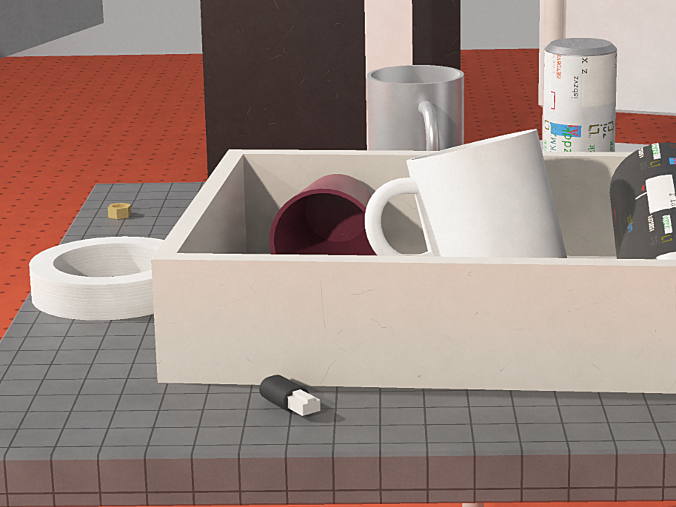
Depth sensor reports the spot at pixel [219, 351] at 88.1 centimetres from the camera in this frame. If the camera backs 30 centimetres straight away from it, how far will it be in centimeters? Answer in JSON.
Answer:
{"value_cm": 118.1}
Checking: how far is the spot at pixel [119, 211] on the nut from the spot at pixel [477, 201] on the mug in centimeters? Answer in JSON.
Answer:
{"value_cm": 34.3}
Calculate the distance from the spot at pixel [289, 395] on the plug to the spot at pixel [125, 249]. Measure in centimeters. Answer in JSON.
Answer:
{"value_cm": 24.5}
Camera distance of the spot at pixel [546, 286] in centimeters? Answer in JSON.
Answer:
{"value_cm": 85.2}
